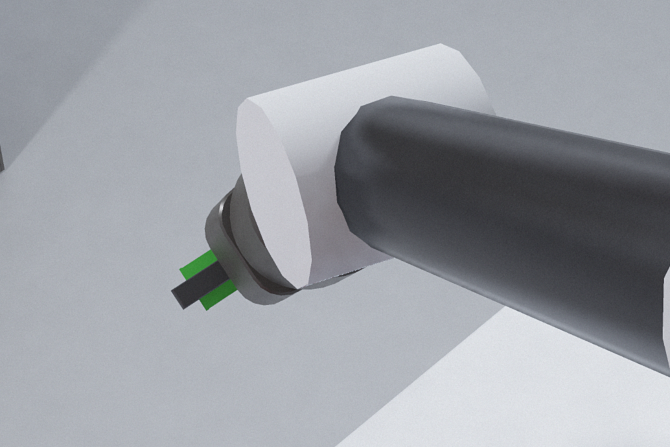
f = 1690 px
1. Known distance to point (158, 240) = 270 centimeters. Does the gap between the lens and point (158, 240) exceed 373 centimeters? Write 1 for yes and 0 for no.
0
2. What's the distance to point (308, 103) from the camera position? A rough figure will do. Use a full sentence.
The z-distance from the camera to point (308, 103) is 74 centimeters.
